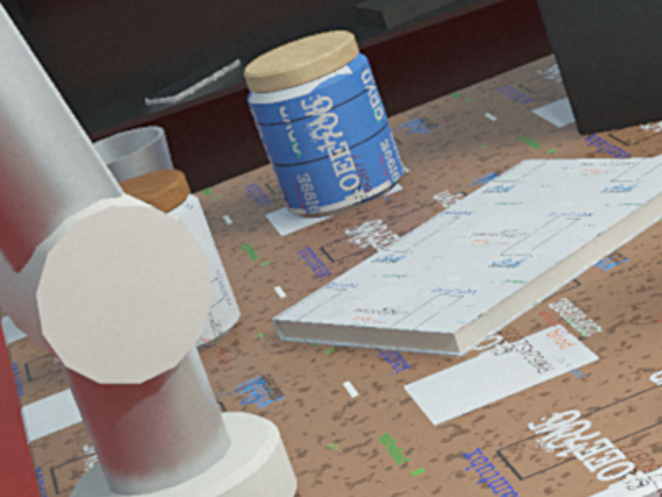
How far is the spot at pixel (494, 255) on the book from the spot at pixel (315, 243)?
216 mm

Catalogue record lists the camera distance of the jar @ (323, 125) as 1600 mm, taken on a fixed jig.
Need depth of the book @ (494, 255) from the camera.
1373 mm

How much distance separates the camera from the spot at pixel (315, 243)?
1578 mm

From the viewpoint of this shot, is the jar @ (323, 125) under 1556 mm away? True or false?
False

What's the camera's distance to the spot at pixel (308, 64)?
1590 mm

